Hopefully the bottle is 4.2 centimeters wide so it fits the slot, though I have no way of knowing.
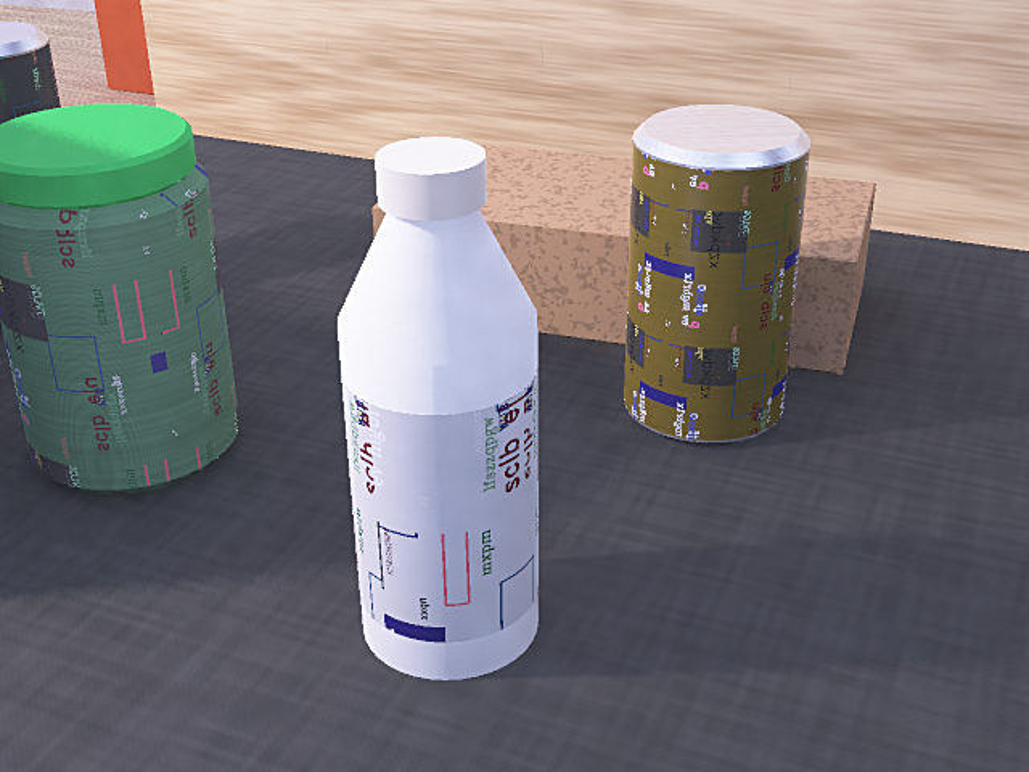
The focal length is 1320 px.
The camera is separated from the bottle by 36.6 centimeters.
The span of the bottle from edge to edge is 5.6 centimeters.
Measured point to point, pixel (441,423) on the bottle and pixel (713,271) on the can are 16.3 centimeters apart.
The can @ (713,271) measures 6.4 centimeters across.
